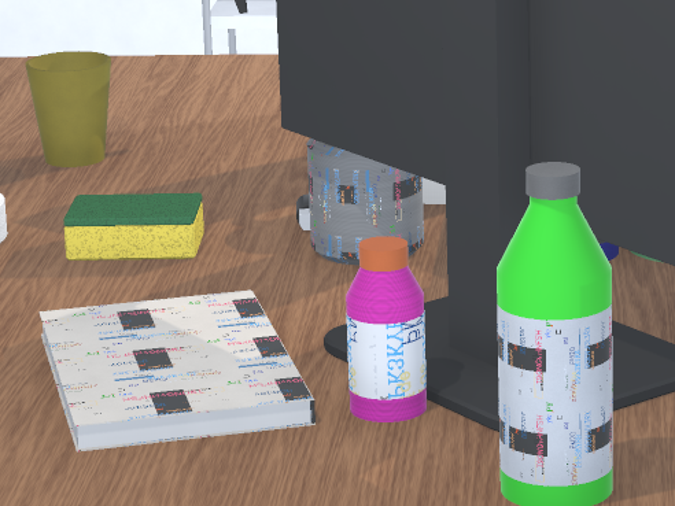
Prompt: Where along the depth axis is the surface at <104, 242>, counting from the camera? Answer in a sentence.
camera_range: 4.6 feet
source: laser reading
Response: The camera sees the surface at <104, 242> at a depth of 4.6 feet.

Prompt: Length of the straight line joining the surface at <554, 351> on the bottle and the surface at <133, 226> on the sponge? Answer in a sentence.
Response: Between the surface at <554, 351> on the bottle and the surface at <133, 226> on the sponge, the distance is 1.3 feet.

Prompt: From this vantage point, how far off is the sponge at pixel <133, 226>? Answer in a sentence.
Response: Relative to the camera, the sponge at pixel <133, 226> sits at a depth of 4.6 feet.

